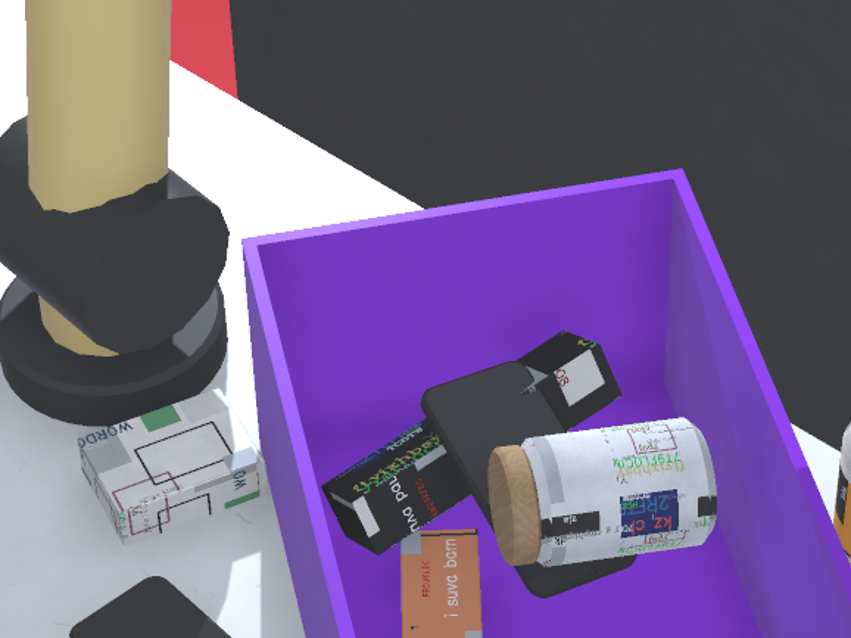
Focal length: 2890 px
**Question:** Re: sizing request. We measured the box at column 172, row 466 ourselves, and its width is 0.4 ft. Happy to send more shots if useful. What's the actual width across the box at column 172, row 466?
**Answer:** 0.4 ft wide.

